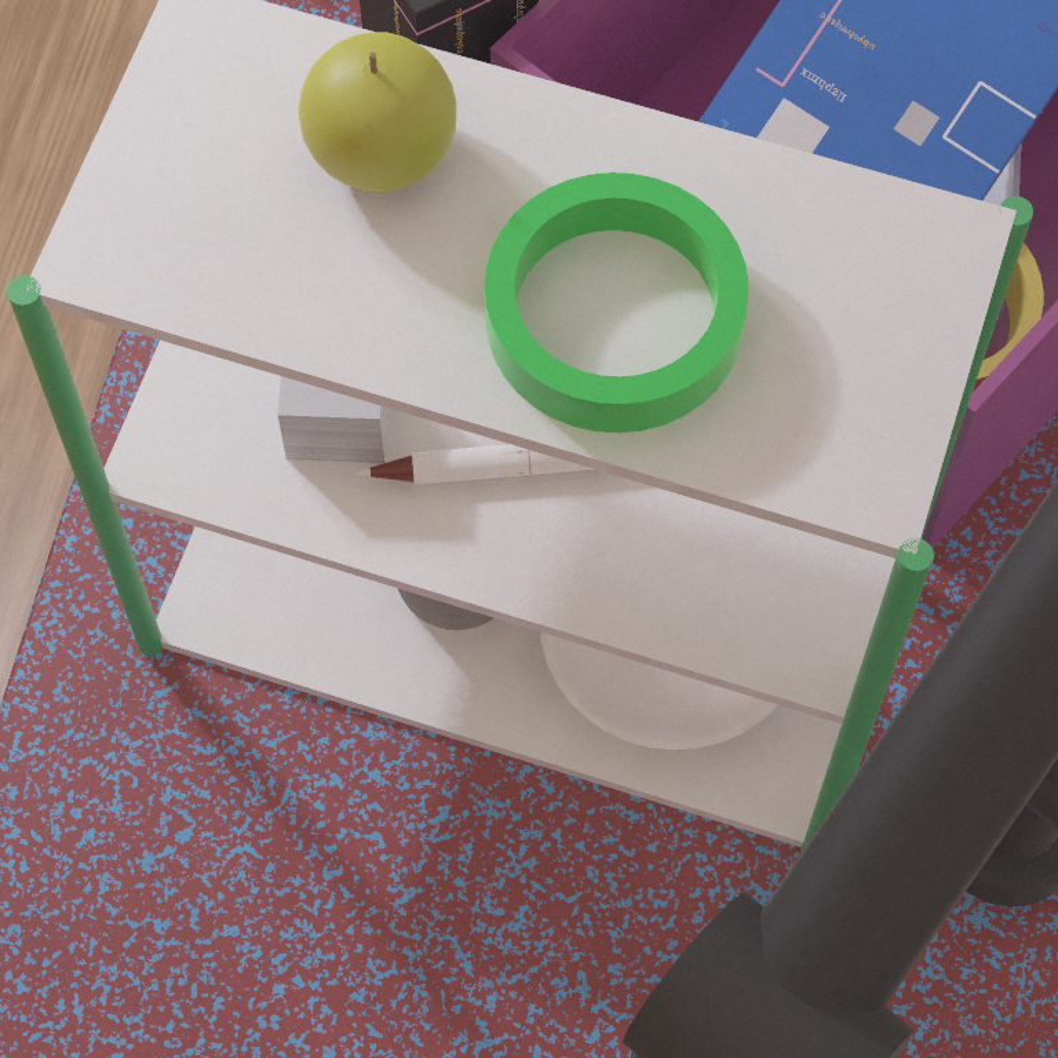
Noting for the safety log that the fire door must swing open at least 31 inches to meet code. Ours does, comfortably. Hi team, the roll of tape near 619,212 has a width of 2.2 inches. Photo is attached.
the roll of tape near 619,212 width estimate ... 2.2 inches
